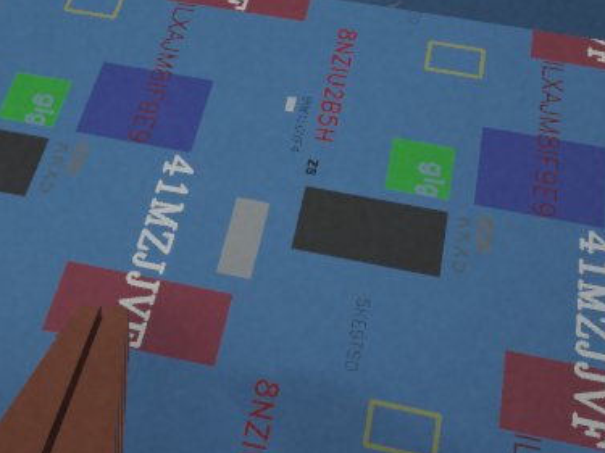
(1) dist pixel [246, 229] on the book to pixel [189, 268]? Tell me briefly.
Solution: Close to 1.1 cm.
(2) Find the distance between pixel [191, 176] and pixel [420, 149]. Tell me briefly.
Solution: I get 3.8 cm.
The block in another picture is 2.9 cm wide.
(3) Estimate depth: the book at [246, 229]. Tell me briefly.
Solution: I'd estimate 12.8 cm.
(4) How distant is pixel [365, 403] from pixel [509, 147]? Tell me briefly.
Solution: About 5 cm apart.
